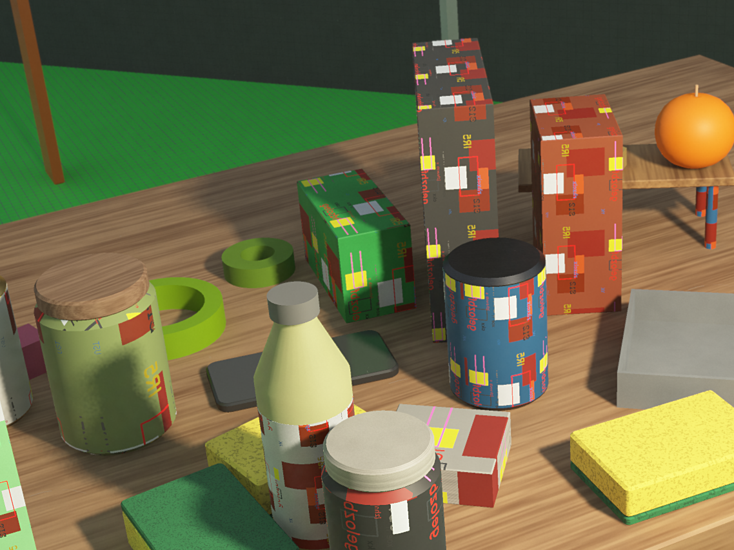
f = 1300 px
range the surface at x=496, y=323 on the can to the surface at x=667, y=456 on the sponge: 6 inches
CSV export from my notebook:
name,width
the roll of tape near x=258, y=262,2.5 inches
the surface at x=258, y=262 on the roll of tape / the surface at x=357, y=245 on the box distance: 5.4 inches
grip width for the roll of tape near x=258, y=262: 2.5 inches
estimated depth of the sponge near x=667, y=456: 32.6 inches
